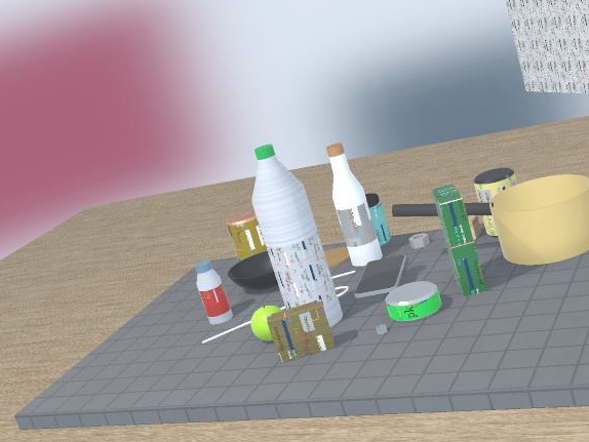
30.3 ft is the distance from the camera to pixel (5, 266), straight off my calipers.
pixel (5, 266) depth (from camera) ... 30.3 ft
